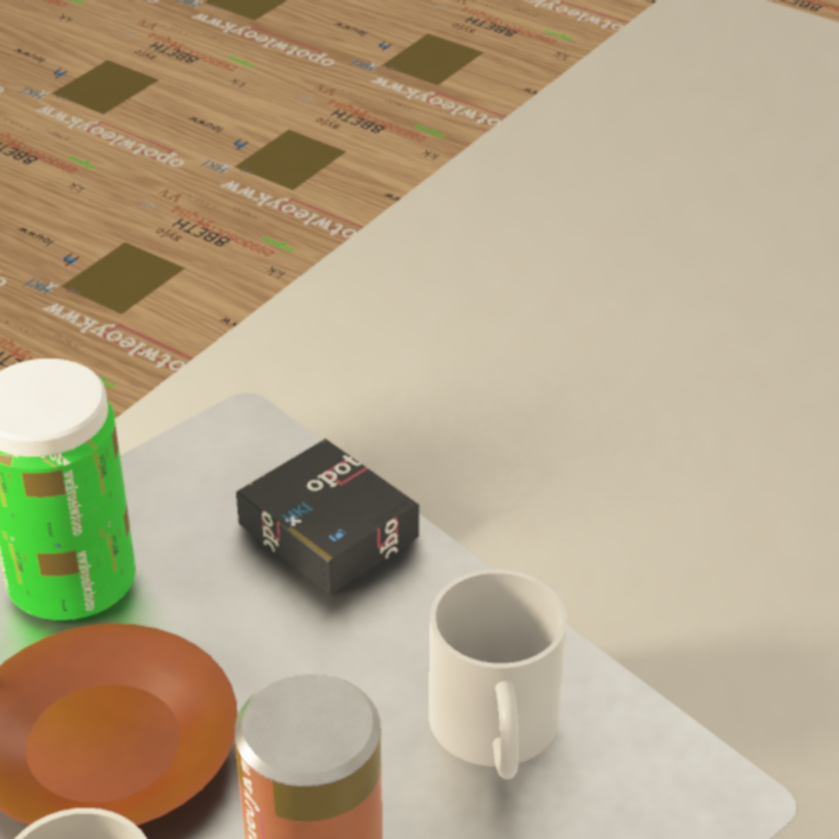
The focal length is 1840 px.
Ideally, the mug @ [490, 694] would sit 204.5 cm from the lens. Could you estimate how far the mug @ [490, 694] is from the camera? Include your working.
Actual size ≈ 11.3 cm
Endpoints: (496, 768), (499, 570)
Size in pixels = √((499 - 496)² + (768 - 570)²) = 198 px
Depth = focal length · actual size / size in pixels = 1840 · 11.3 / 198 = 105.0 cm
